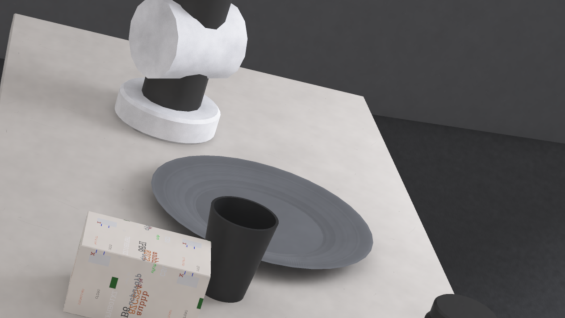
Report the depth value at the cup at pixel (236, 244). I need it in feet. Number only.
4.5

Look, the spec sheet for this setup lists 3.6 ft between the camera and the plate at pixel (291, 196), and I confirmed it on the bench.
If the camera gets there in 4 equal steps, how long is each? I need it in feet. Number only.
0.9

